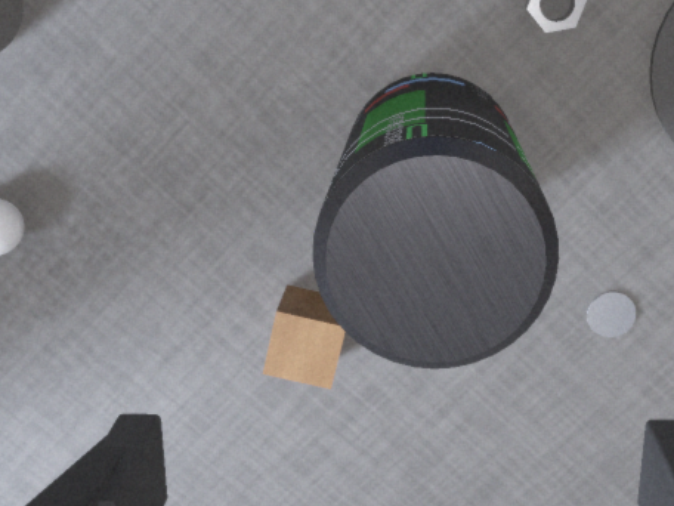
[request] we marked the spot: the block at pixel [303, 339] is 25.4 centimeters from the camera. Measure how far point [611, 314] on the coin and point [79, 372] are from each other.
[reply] About 16.8 centimeters.
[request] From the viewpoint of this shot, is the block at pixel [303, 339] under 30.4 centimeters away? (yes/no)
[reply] Yes.
